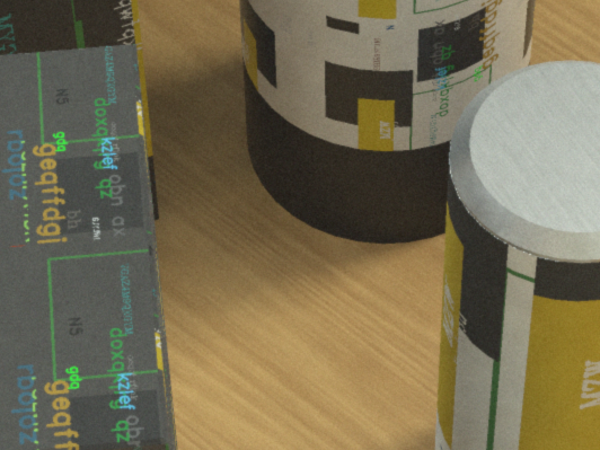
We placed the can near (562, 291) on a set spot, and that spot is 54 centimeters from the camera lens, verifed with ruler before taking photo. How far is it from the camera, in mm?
The distance between the lens and the can near (562, 291) is 540 mm.
